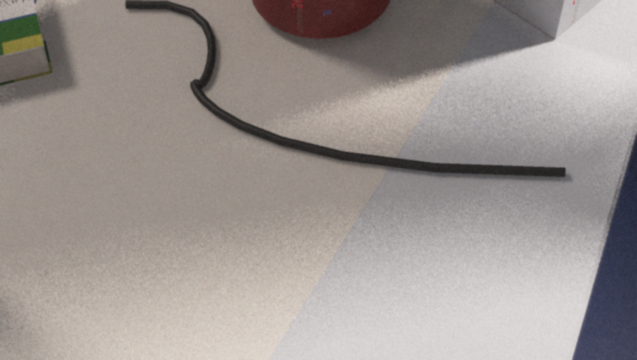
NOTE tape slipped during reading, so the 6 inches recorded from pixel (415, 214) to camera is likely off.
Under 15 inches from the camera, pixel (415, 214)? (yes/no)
No.
